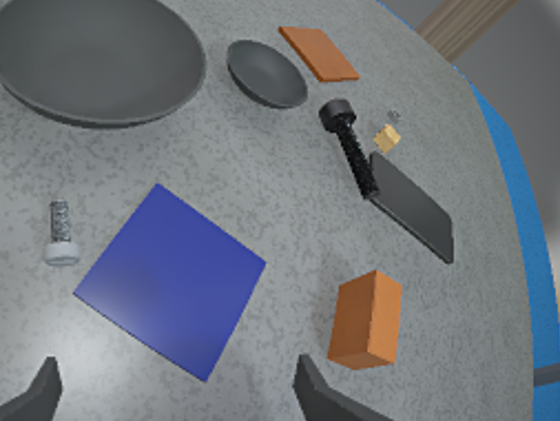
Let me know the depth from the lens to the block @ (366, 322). Roughly 26.1 cm.
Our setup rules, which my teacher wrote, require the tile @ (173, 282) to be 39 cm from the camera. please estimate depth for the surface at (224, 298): Roughly 24.4 cm.
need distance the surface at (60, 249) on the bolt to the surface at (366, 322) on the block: Roughly 21.2 cm.
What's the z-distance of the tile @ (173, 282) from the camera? Roughly 22.8 cm.
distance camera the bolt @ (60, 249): Roughly 17.7 cm.
